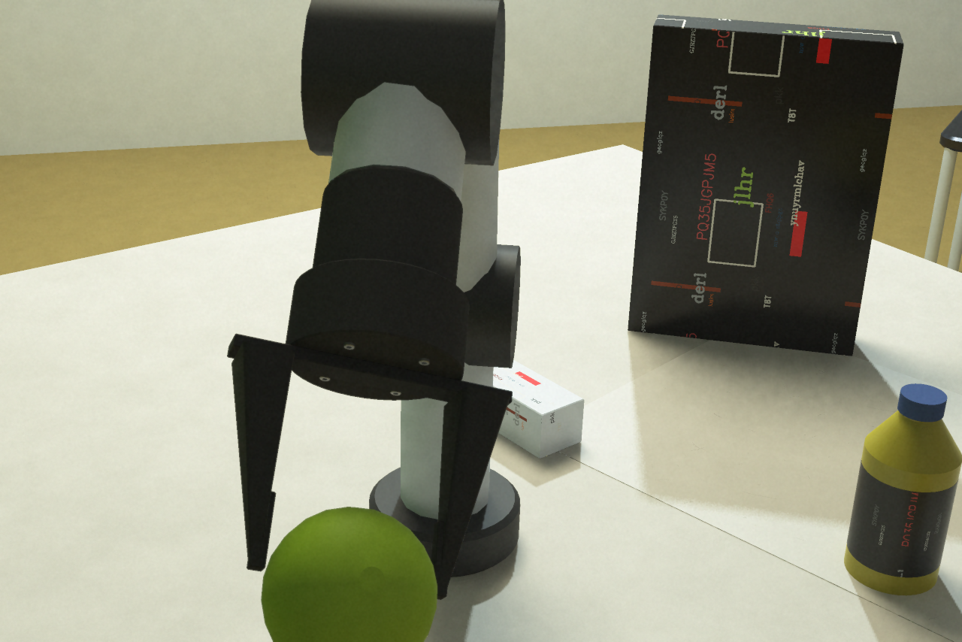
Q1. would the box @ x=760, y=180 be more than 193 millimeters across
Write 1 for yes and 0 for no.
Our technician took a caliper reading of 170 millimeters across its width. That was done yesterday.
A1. 0

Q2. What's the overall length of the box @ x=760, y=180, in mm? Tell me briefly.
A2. 240 millimeters.

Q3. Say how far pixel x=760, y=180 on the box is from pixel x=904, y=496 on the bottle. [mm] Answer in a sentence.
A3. It comes to 322 millimeters.

